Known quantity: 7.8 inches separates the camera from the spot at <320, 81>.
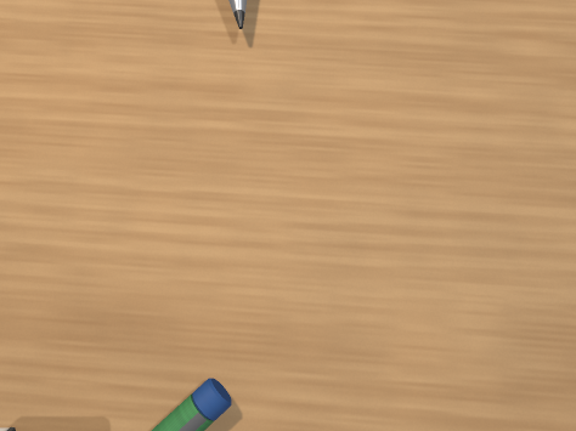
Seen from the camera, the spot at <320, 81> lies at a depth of 7.8 inches.
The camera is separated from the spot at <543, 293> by 6.7 inches.
